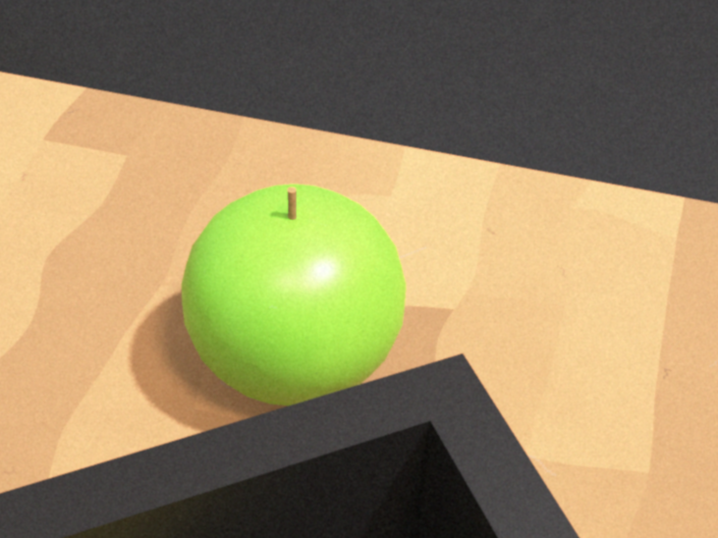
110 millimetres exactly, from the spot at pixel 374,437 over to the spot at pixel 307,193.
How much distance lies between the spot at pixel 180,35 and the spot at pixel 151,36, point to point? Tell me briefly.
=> Straight line: 27 millimetres.
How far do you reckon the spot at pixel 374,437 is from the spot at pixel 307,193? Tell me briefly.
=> It comes to 110 millimetres.
